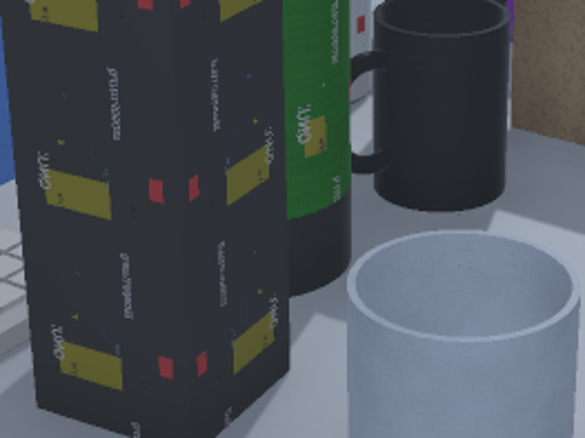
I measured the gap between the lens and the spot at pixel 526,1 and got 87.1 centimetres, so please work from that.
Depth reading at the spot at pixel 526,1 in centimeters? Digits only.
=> 87.1
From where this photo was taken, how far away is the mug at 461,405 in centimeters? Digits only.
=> 52.8
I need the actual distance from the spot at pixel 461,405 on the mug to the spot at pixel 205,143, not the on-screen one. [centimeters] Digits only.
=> 13.6
